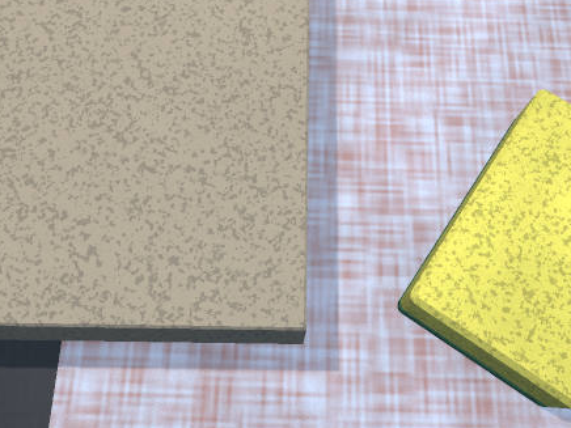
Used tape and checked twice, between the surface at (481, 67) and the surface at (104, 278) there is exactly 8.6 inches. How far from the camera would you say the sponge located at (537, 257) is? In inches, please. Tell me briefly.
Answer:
The camera is 8.9 inches from the sponge located at (537, 257).
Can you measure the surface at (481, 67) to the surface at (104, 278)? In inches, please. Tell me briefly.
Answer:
8.6 inches, as you mentioned.
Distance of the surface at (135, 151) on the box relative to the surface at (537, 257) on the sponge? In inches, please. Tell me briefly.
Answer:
It comes to 6.6 inches.
